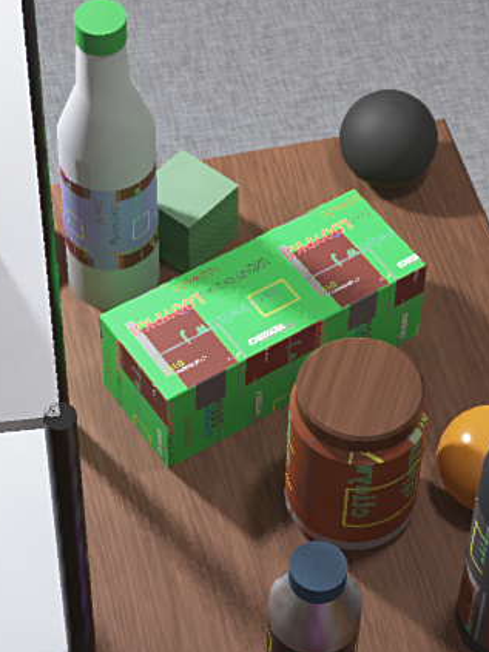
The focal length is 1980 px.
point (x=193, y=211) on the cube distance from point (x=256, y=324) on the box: 0.118 m
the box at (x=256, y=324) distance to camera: 1.193 m
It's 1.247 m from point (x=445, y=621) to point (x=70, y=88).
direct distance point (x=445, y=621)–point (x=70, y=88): 1.247 m
